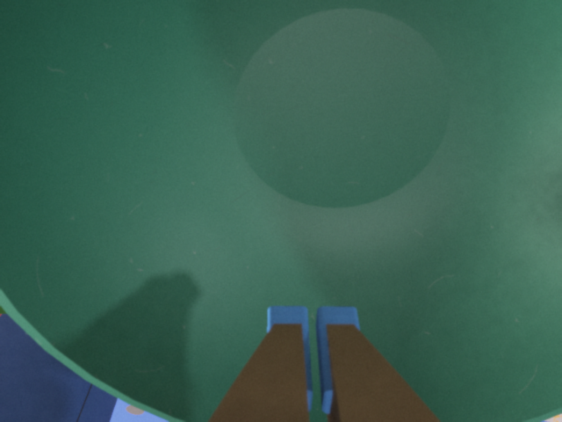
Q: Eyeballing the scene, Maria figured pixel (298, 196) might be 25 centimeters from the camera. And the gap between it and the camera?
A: 16.3 centimeters.
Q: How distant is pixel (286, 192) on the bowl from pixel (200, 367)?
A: 6.5 centimeters.
